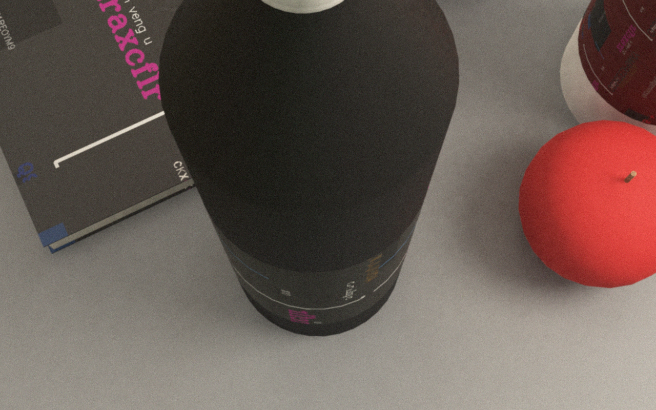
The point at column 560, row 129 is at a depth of 52 cm.
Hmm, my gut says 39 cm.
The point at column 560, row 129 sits 52 cm from the camera.
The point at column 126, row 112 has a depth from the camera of 51 cm.
